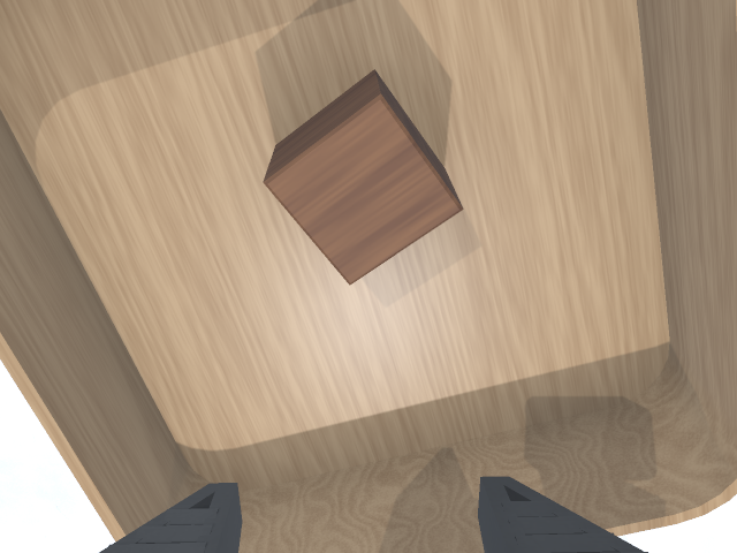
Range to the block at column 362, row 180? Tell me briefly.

Somewhere near 24.4 cm.

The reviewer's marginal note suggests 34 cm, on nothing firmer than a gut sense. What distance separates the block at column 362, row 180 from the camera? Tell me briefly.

About 24.4 cm.

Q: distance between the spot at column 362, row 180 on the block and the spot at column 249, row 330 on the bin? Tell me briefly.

Just about 12.2 cm.

